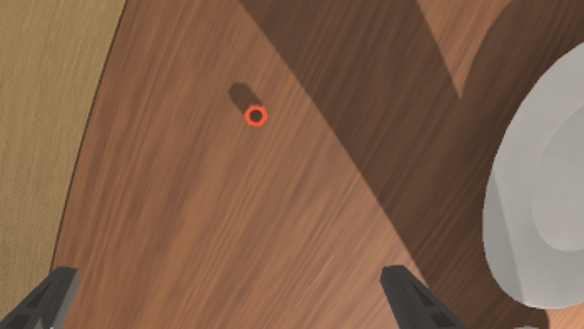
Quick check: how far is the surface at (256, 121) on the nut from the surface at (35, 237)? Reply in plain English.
I'd say 125.7 centimeters.

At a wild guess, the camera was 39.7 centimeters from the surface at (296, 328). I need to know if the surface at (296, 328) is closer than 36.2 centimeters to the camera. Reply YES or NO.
YES

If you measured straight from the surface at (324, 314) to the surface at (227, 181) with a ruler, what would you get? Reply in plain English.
About 10.7 centimeters, straight-line.

